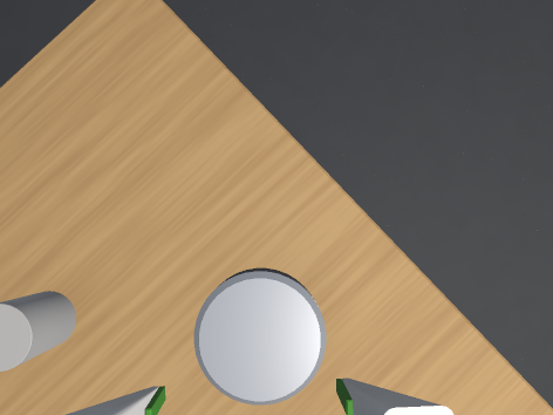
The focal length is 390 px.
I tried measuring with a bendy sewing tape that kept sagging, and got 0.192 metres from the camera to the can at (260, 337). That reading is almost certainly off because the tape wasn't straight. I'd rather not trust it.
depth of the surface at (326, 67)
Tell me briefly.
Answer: The camera is 0.998 metres from the surface at (326, 67).
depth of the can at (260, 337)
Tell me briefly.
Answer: 0.246 metres or so.
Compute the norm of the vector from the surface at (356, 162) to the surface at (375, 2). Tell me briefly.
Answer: About 0.405 metres apart.
